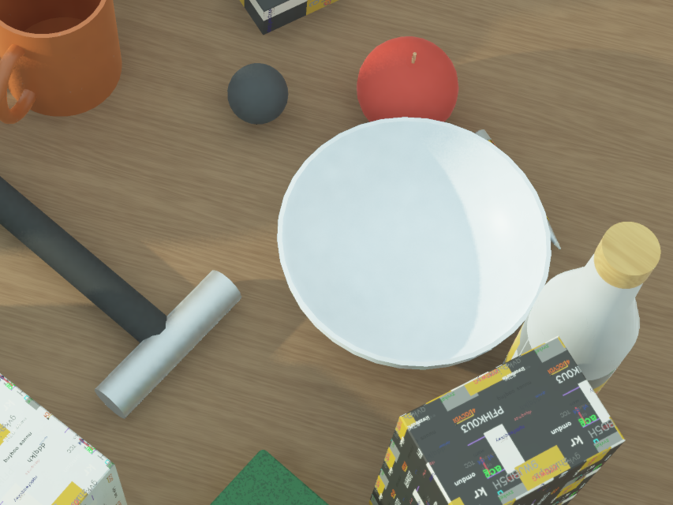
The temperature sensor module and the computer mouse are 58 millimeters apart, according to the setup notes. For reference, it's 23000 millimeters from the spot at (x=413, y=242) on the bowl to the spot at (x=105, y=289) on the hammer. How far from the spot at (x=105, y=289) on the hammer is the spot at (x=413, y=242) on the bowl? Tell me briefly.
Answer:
Roughly 212 millimeters. The 23000 millimeters figure must have the wrong number or unit.
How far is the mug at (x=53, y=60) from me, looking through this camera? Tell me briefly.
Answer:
Estimated at 878 millimeters.
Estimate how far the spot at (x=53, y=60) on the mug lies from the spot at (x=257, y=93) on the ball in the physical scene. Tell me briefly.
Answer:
Estimated: 139 millimeters.
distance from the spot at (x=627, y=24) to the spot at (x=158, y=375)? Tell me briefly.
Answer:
About 448 millimeters.
